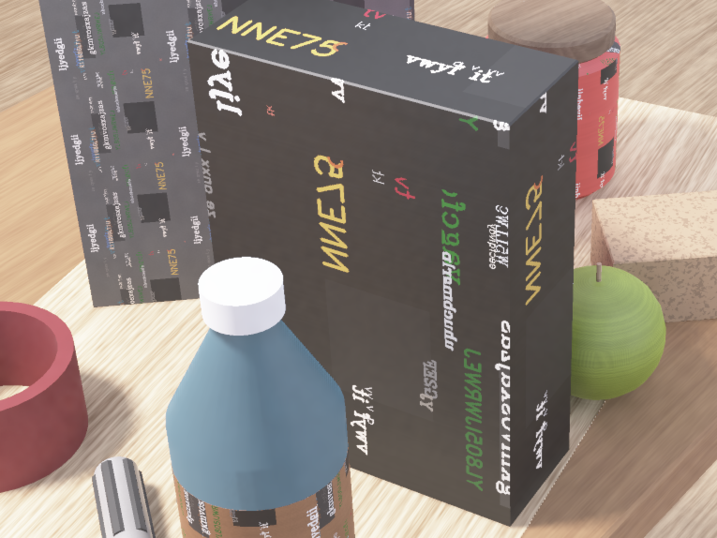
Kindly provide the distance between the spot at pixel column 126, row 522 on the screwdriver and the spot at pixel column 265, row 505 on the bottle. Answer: 159 millimeters
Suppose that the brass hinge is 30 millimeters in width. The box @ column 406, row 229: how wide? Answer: 167 millimeters
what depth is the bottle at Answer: 621 millimeters
